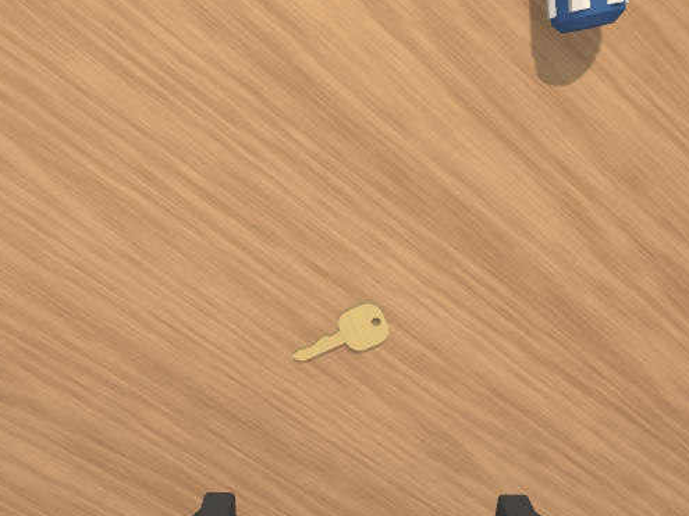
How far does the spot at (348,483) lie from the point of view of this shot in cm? 23.9 centimeters
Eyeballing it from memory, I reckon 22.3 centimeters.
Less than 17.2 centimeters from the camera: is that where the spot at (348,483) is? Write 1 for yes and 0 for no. 0
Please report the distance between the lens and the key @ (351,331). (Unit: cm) 21.3 centimeters
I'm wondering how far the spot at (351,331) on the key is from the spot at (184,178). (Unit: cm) 9.1 centimeters
